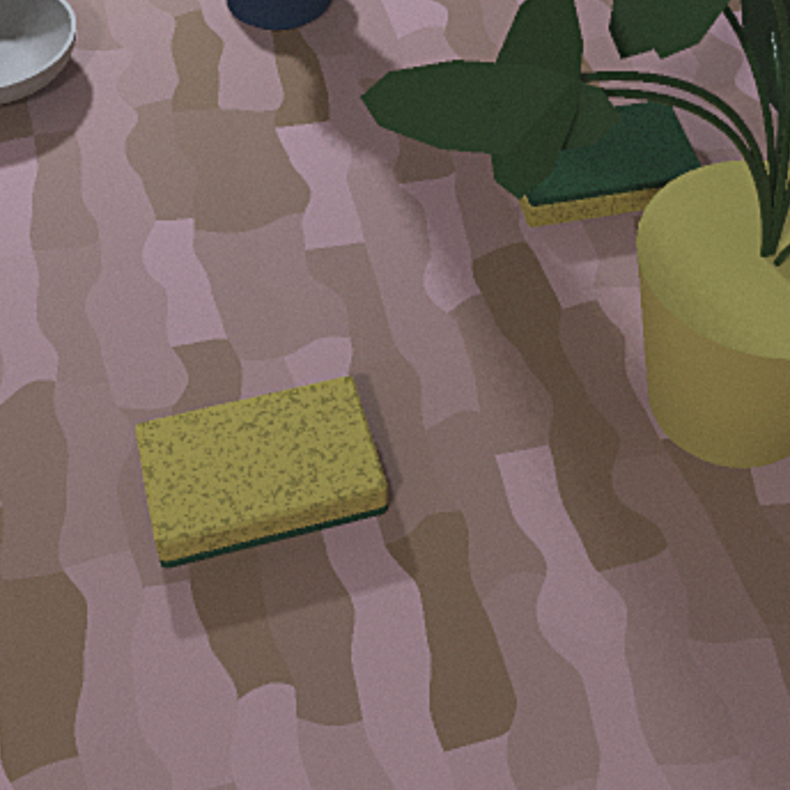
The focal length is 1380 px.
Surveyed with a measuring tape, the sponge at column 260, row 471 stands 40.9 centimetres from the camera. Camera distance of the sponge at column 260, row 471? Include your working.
Distance from the camera ≈ 40.9 cm, as given
Answer: 40.9 cm
